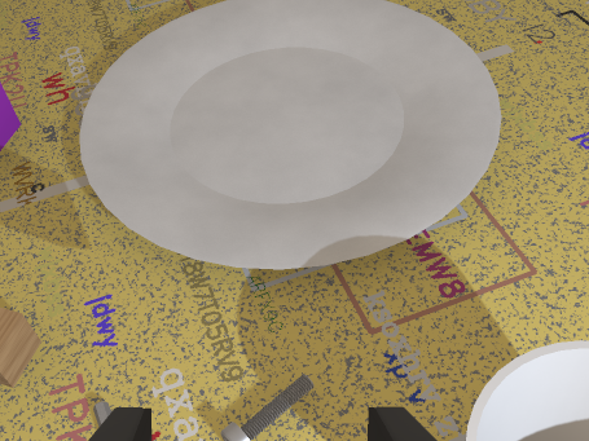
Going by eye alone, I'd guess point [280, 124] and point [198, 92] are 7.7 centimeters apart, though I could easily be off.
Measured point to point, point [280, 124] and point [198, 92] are 6.6 centimeters apart.
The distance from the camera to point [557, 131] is 39.7 centimeters.
